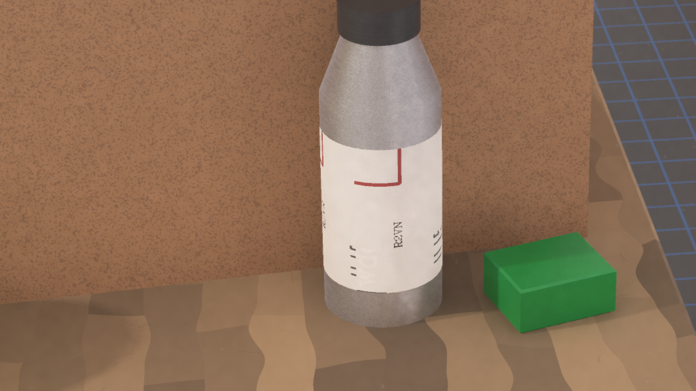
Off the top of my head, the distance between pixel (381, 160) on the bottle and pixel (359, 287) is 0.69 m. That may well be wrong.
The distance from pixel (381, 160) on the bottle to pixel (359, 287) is 0.054 m.
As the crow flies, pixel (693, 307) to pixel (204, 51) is 1.881 m.
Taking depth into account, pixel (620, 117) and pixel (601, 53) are 0.185 m apart.
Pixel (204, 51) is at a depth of 0.932 m.
